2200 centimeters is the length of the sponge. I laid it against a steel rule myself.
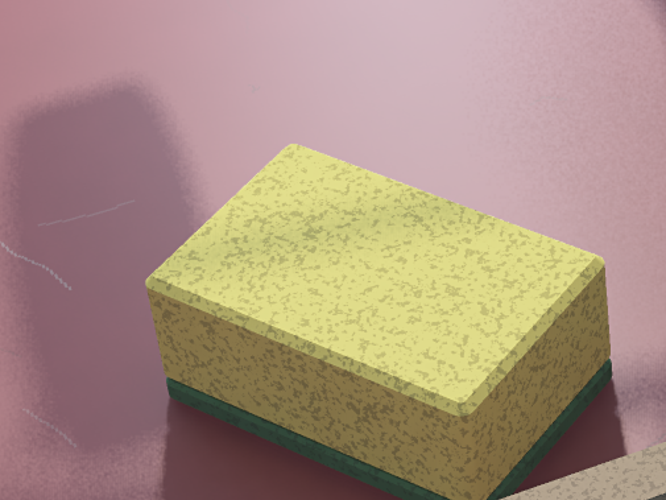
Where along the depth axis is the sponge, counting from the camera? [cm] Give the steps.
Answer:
2200 centimeters can't be right, so I'll go by the picture.
Physical span ≈ 9.8 cm
Edges: (188, 241), (580, 412)
Span in pixels = √((580 − 188)² + (412 − 241)²) = 428 px
Focal length ≈ 2840 px
Depth = focal length × physical span ÷ span in pixels = 2840 × 9.8 ÷ 428 = 65.0 cm
